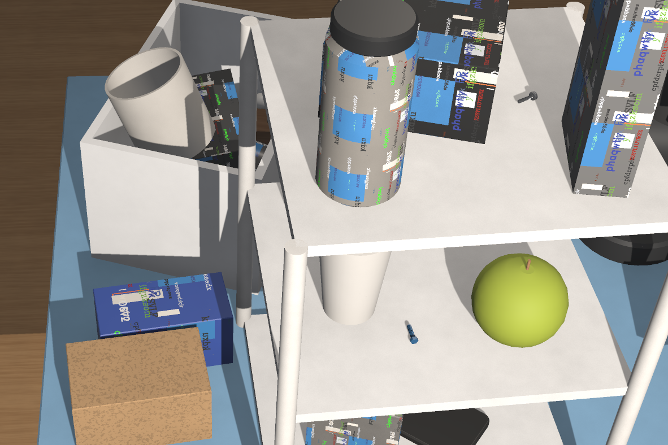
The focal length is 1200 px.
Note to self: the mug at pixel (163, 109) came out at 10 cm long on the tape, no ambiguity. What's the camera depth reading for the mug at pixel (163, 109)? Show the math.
Actual size ≈ 10.0 cm, as given
Endpoints: (134, 55), (185, 157)
Size in the image = √((185 - 134)² + (157 - 55)²) = 114 px
Depth = focal length × actual size / size in the image = 1200 × 10.0 / 114 = 105.3 cm
